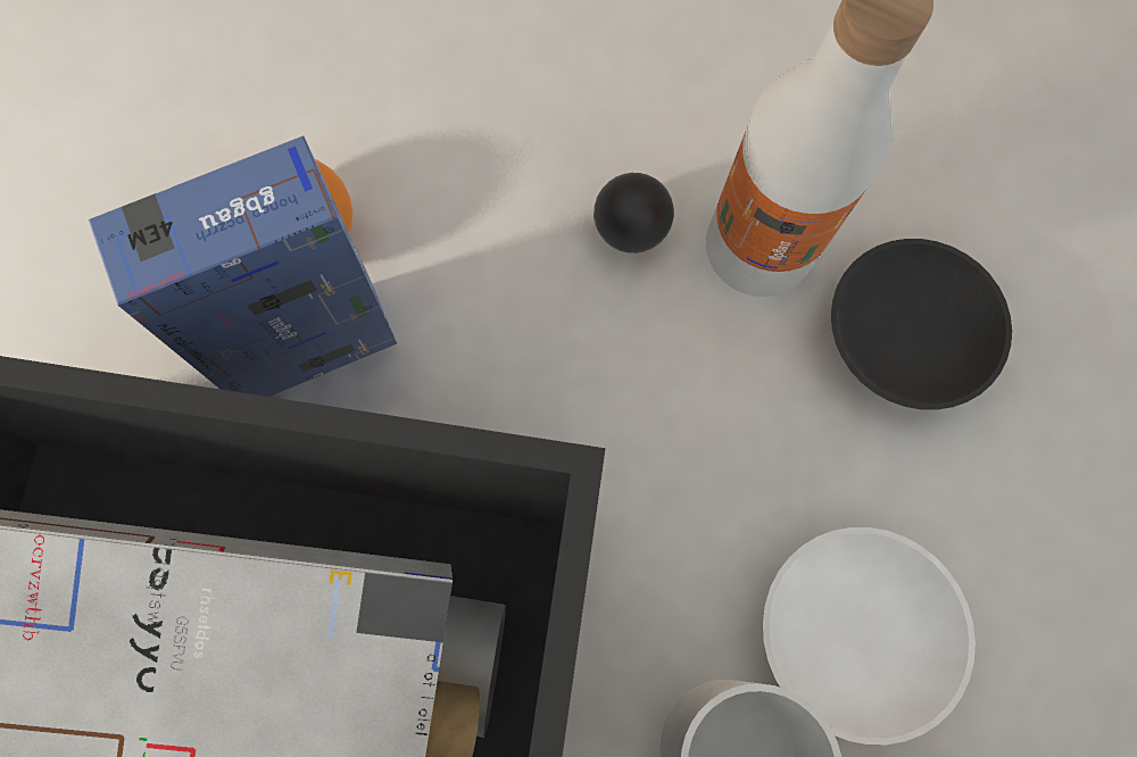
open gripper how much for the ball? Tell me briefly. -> Around 4.1 cm across.
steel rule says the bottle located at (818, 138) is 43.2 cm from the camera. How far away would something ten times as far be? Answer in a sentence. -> That comes to 432 cm.
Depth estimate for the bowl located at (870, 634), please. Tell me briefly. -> 53.4 cm from the camera.
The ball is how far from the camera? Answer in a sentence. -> The depth is 55.7 cm.
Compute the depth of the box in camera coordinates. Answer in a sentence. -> The depth is 42.5 cm.
